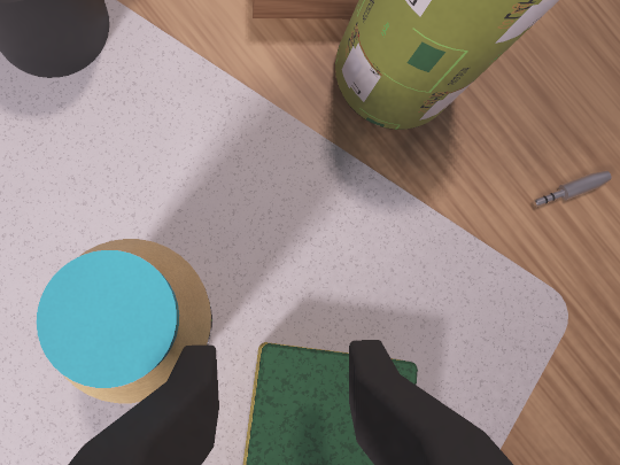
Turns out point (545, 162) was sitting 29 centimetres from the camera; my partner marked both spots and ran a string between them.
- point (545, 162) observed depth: 29 centimetres.
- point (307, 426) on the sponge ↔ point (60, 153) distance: 13 centimetres.
